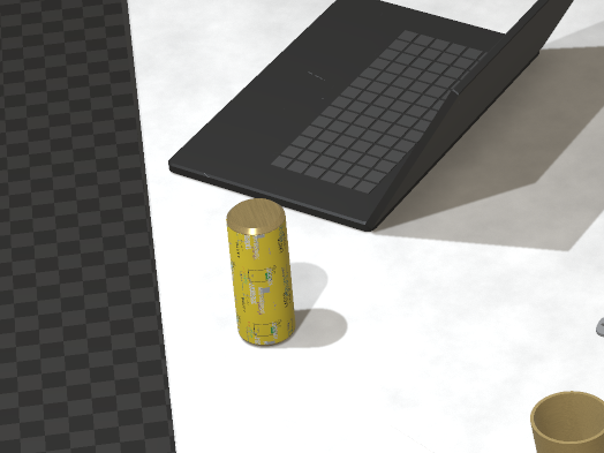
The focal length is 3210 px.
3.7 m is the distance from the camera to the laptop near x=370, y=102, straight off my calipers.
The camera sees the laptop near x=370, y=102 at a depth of 3.7 m.
